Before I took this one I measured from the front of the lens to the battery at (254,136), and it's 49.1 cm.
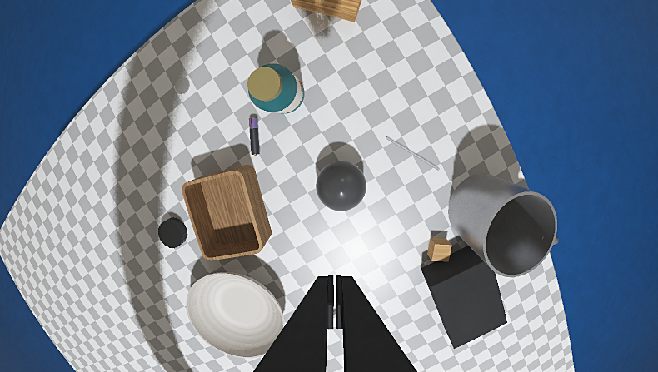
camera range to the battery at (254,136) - 49.1 cm
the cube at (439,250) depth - 49.6 cm
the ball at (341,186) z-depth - 43.7 cm
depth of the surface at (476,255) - 48 cm
